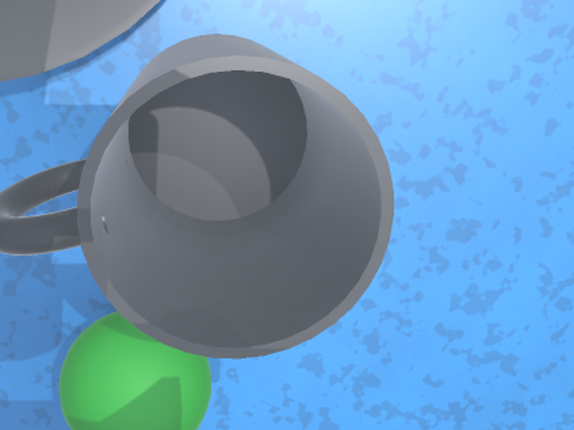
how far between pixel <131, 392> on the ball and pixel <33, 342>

Roughly 0.071 m

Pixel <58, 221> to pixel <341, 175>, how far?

Roughly 0.081 m

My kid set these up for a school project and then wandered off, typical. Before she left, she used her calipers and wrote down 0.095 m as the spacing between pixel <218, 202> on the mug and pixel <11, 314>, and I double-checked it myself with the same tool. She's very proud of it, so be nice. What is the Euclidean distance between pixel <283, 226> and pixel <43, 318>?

Roughly 0.108 m

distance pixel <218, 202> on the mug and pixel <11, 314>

0.095 m

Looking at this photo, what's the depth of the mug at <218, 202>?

Roughly 0.249 m

